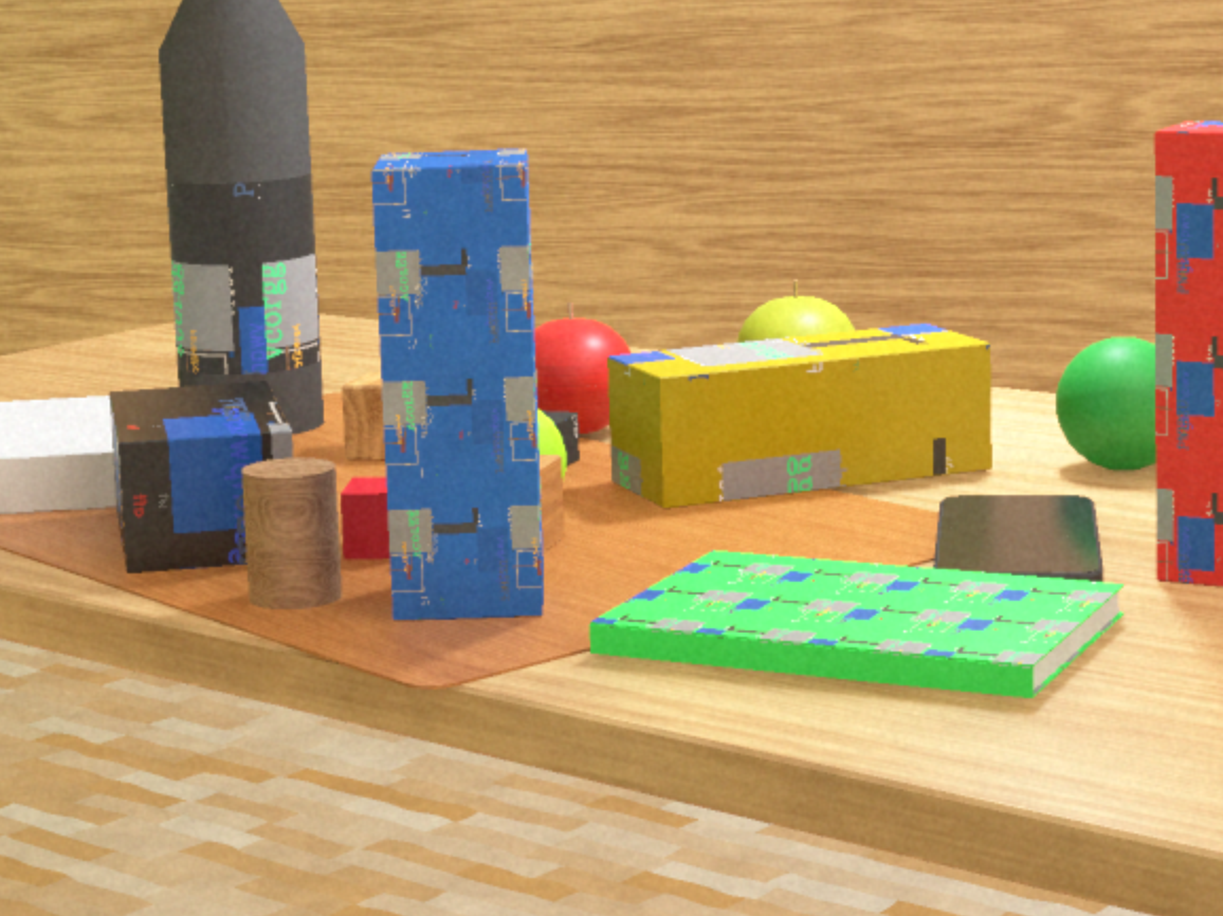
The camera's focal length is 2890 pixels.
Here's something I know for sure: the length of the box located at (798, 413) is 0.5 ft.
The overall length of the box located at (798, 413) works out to 0.5 ft.
